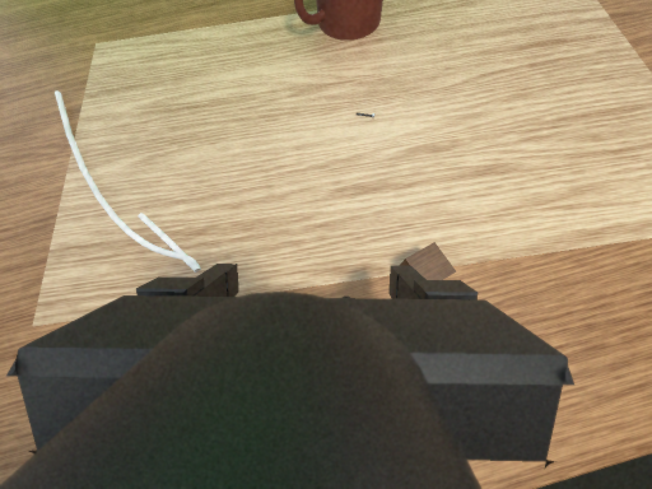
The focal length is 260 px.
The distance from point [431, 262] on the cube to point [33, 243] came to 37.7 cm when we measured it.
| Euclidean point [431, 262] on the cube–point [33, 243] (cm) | 37.7 |
